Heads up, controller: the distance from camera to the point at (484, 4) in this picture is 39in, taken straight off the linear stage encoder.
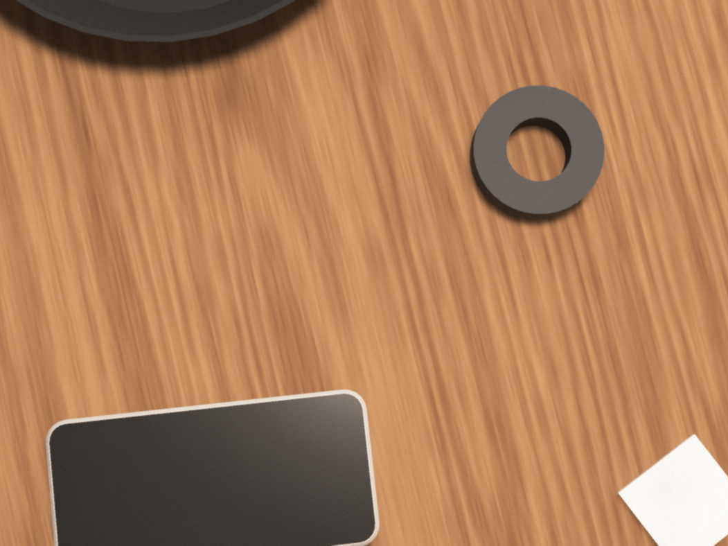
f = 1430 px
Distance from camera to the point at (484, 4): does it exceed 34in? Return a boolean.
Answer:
True
